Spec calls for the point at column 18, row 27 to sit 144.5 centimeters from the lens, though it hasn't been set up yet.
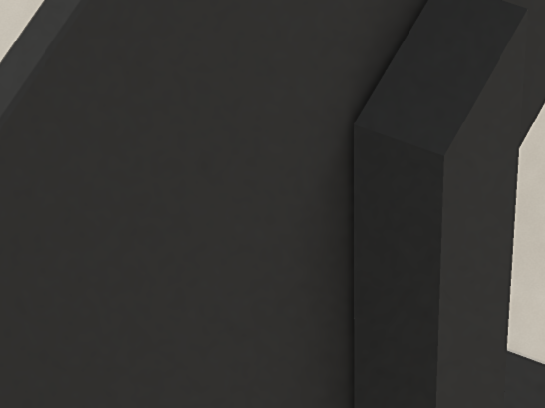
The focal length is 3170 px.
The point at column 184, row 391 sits 75.5 centimeters from the camera.
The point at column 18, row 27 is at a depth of 120.8 centimeters.
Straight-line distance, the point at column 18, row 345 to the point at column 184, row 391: 12 centimeters.
